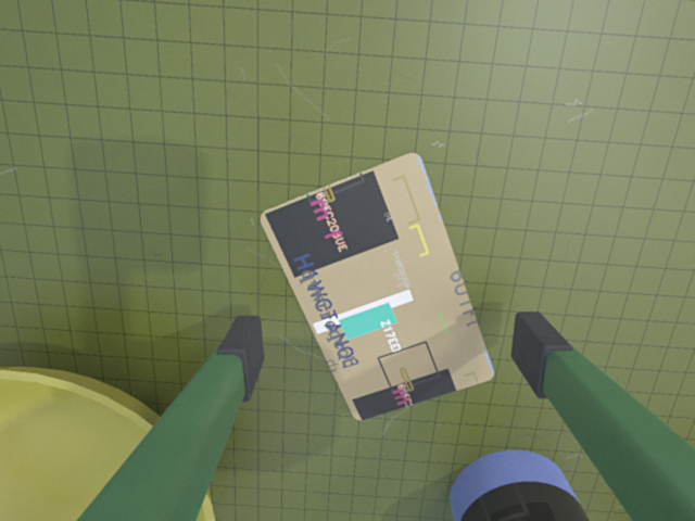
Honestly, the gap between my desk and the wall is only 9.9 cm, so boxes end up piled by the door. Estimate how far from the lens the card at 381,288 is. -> 14.7 cm
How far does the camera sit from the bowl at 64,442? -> 16.6 cm
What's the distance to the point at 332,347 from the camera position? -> 15.4 cm
